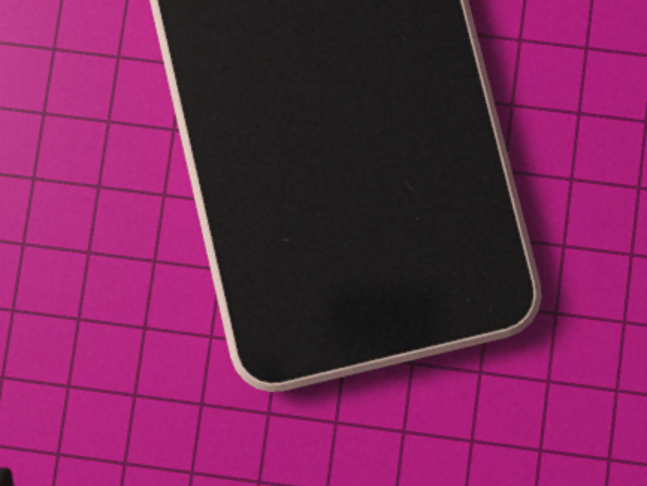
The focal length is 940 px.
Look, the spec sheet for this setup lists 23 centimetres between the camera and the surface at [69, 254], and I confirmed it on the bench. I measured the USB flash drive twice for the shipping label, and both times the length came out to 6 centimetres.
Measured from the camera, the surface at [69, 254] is 23 centimetres away.
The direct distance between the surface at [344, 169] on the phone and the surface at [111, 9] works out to 7 centimetres.
